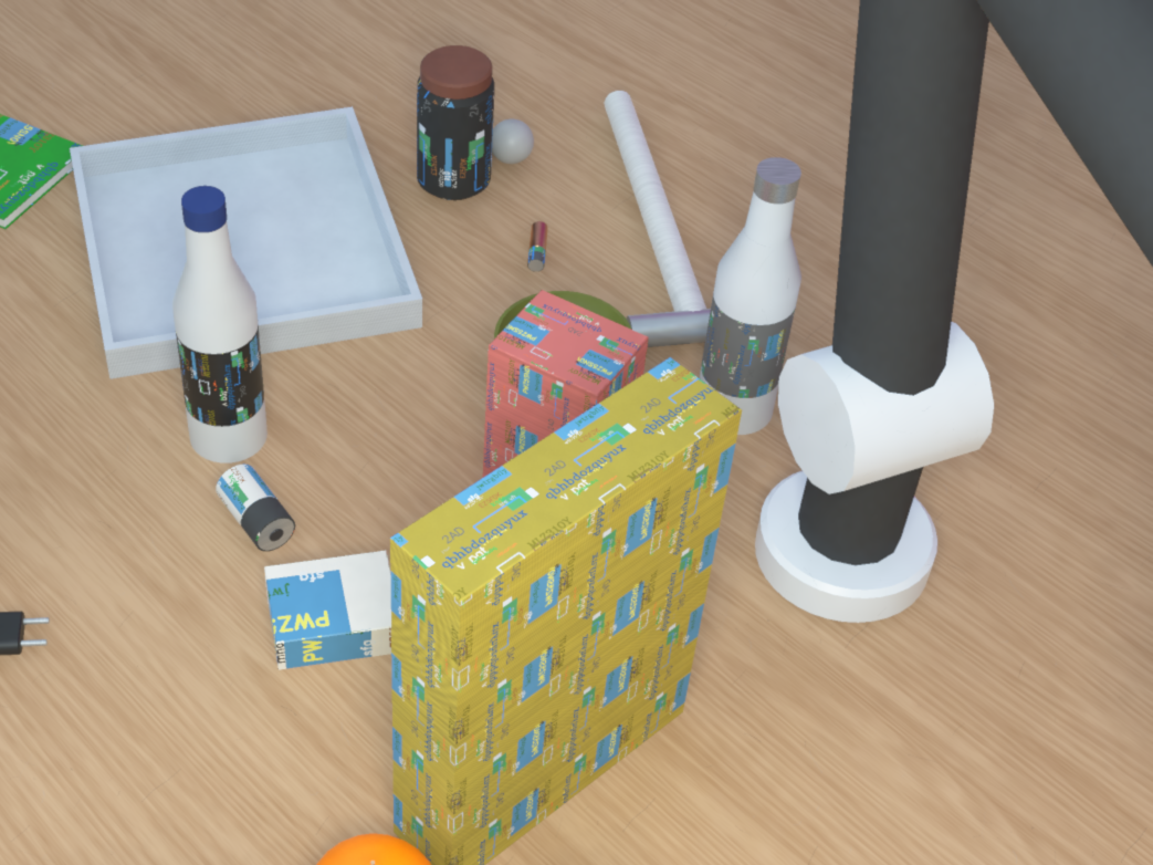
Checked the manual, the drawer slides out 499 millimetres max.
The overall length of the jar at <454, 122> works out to 132 millimetres.
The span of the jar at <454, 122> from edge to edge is 64 millimetres.
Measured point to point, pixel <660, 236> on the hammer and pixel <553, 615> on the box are 602 millimetres apart.
